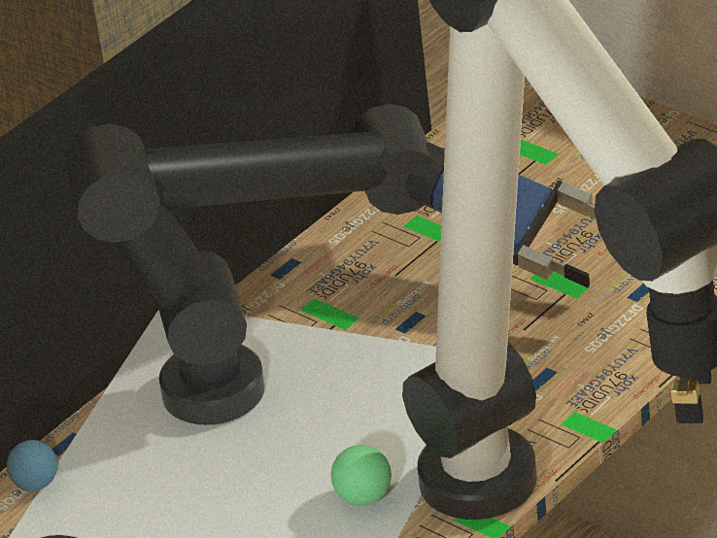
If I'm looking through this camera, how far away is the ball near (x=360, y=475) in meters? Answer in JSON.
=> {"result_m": 3.98}
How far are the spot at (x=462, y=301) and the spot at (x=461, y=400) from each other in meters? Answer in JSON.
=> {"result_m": 0.15}
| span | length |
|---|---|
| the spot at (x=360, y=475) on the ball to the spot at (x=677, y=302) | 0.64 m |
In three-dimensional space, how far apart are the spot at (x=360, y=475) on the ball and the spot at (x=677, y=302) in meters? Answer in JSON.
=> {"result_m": 0.64}
